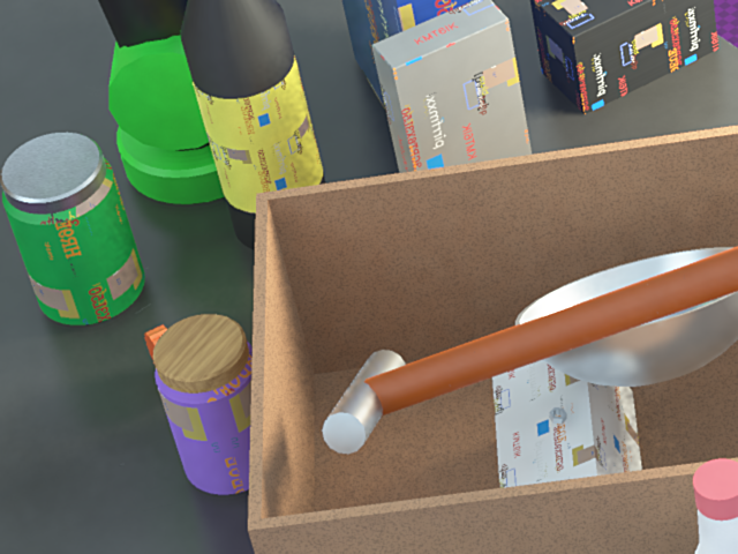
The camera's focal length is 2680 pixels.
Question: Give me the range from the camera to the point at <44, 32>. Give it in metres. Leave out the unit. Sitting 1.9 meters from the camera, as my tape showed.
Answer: 1.9

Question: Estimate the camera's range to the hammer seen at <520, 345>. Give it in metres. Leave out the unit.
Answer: 1.4

